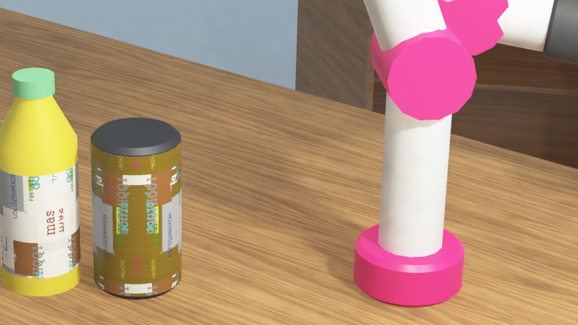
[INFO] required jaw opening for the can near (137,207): 65 mm
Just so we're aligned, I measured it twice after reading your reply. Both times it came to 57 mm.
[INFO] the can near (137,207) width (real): 57 mm
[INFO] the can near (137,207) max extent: 117 mm
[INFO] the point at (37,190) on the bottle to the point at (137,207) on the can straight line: 64 mm
